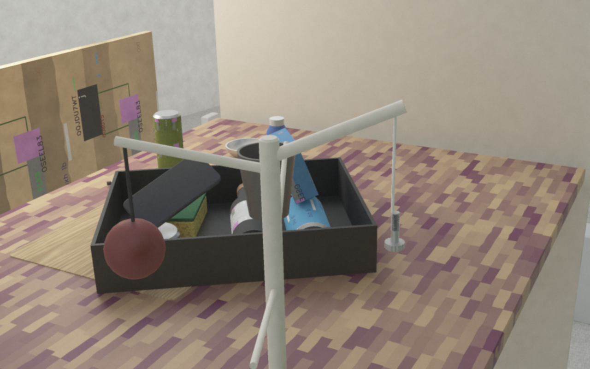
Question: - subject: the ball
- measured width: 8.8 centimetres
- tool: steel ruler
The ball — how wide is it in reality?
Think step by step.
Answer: Real span = 8.8 cm (your figure)
There's nothing to calculate: the width is 8.8 cm.
